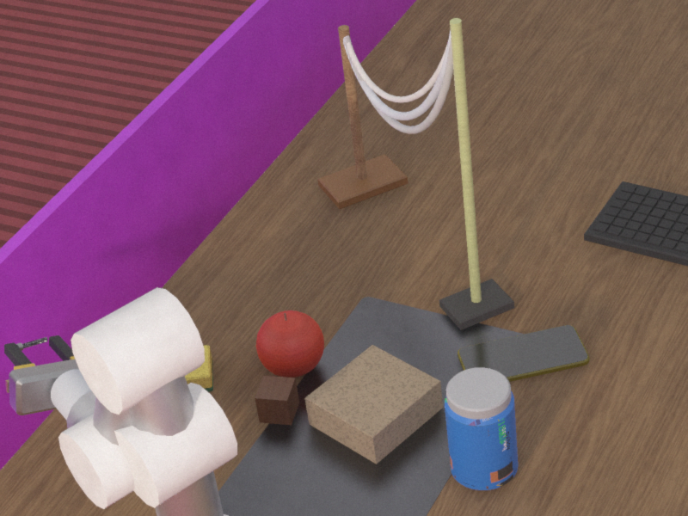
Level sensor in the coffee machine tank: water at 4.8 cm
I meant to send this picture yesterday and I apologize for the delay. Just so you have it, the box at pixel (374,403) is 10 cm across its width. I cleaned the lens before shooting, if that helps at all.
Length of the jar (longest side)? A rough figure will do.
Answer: 11 cm.
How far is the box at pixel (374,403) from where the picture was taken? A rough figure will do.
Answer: 142 cm.
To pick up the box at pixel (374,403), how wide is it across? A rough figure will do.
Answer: 10 cm.
